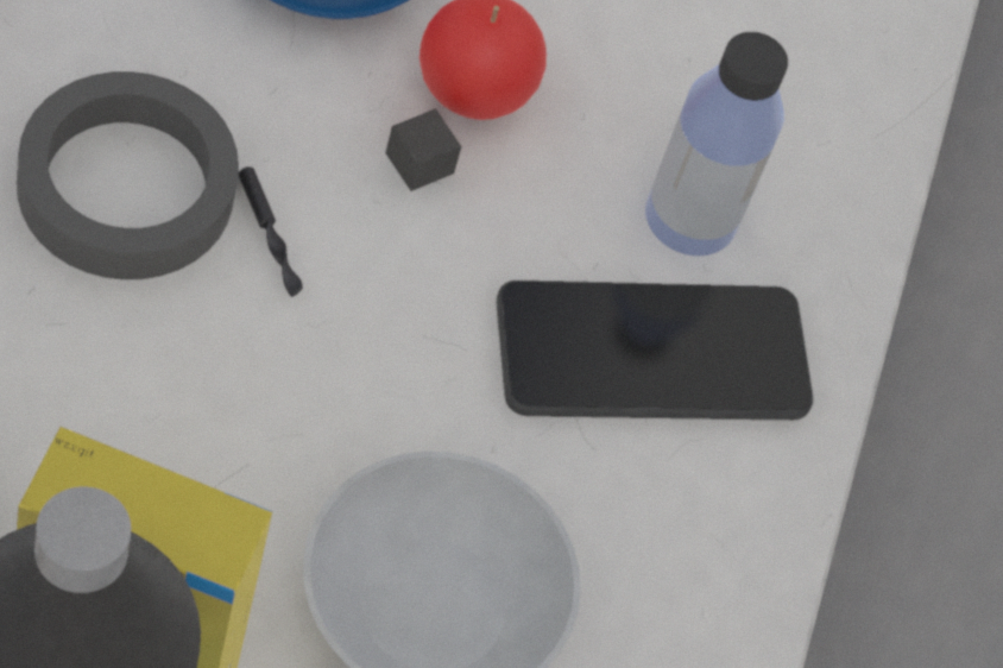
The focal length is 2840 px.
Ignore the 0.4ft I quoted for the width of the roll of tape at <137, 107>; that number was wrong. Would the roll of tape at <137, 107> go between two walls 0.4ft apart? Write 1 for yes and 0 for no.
1
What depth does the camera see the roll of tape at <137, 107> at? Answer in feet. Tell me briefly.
It's about 4.5ft away.
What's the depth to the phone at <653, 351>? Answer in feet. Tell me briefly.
Depth: 4.4ft.
